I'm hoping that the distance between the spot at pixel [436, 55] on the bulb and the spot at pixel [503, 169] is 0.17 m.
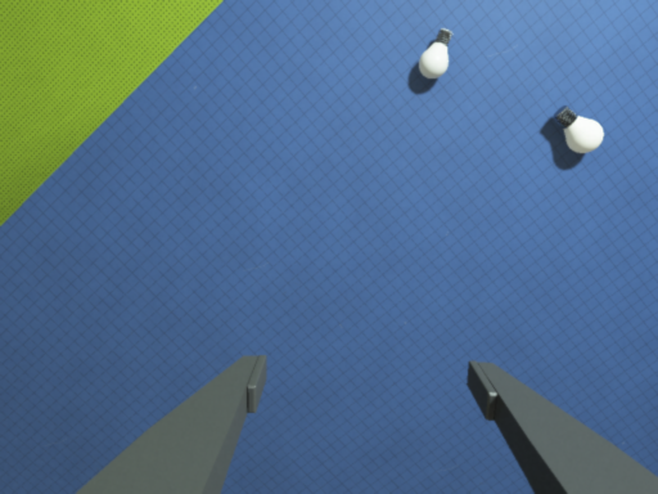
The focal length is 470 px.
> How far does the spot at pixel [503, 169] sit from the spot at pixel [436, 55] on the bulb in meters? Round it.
0.12
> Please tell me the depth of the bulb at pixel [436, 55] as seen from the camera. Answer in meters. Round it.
0.38
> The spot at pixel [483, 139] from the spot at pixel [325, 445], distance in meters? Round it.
0.34
